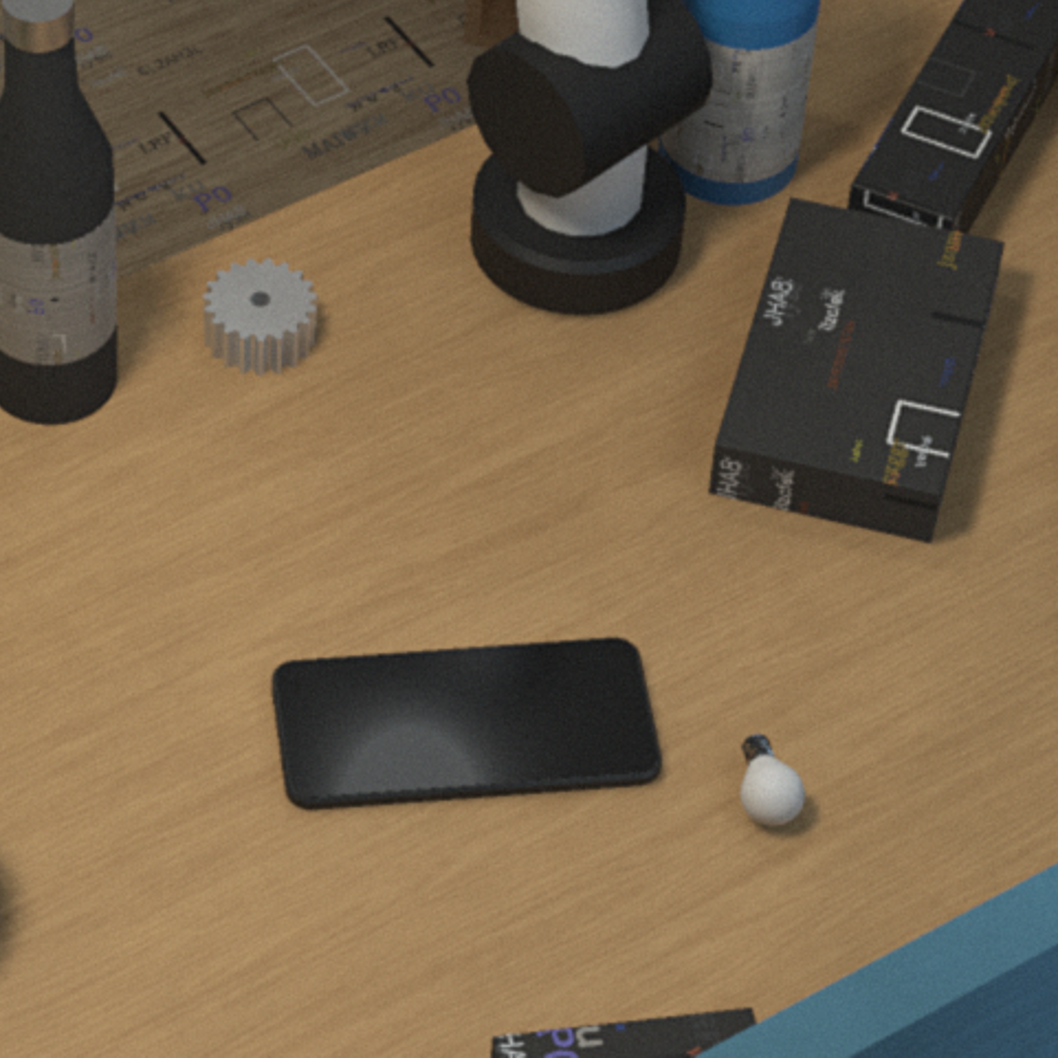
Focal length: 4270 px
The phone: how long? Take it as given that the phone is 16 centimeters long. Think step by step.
Real size = 16.0 cm (from the question)
Answer: 16.0 cm
